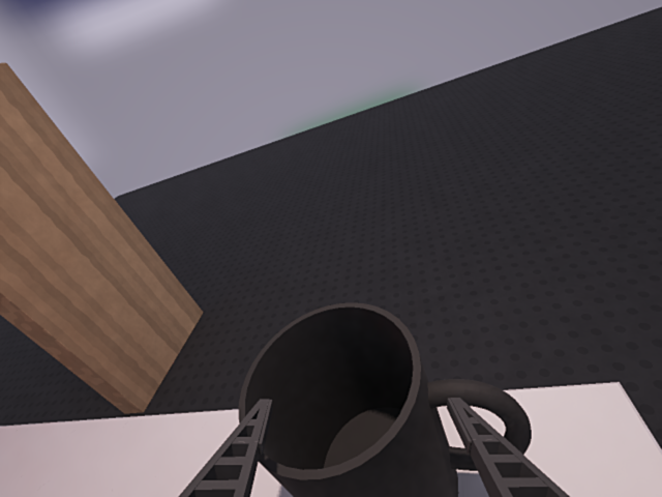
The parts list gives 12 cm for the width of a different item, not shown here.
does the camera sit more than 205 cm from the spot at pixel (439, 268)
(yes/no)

No

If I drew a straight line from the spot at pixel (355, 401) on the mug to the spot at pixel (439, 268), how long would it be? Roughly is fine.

The distance is about 120 cm.

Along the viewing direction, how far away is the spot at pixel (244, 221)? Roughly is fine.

Somewhere near 252 cm.

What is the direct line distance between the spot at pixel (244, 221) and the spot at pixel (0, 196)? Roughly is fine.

Approximately 157 cm.

